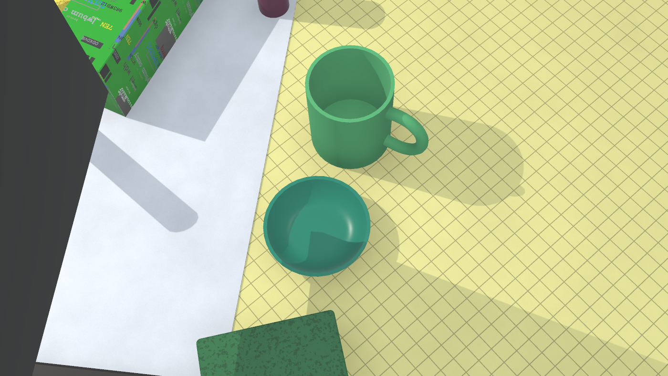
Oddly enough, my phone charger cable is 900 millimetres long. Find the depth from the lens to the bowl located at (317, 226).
612 millimetres.

